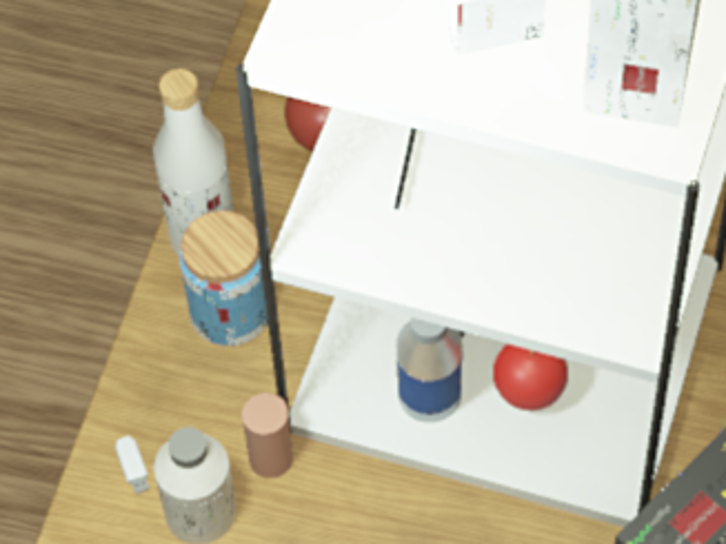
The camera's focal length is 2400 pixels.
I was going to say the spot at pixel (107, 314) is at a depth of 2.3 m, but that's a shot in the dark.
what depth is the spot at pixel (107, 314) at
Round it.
3 m

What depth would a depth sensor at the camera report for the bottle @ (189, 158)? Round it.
2 m

